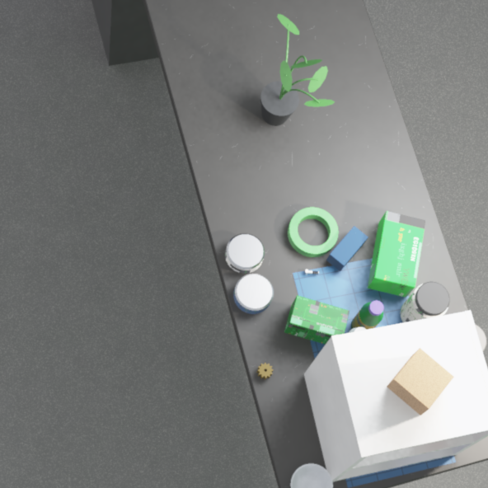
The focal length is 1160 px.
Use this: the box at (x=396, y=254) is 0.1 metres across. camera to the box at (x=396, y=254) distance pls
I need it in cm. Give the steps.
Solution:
Actual span ≈ 10.0 cm (given)
Edge pixels: (374, 250), (419, 258)
Span in the image = √((419 − 374)² + (258 − 250)²) = 46 px
Distance from the camera = focal length × actual span ÷ span in the image = 1160 × 10.0 ÷ 46 = 252.2 cm
